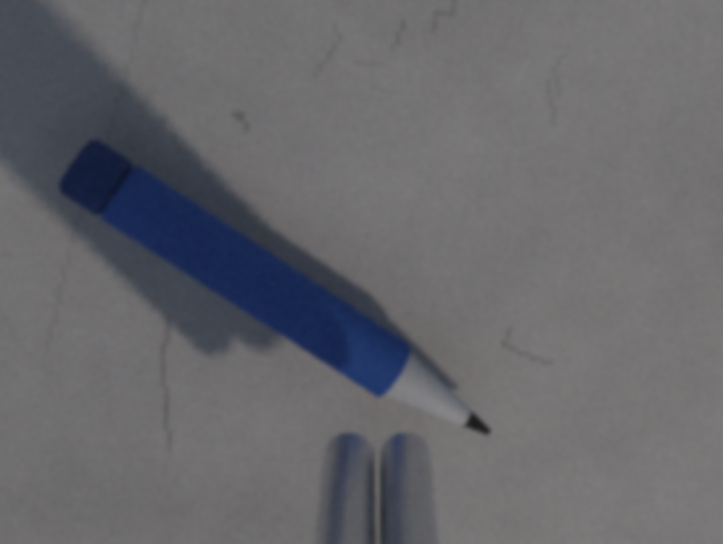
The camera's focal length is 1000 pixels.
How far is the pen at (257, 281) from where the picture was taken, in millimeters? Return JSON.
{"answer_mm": 165}
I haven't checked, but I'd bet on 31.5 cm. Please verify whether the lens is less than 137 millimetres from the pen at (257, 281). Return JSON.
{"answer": false}
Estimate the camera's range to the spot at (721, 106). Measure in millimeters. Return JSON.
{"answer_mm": 170}
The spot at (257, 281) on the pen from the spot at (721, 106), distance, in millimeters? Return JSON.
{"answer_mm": 85}
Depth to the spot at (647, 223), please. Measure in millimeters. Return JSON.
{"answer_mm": 176}
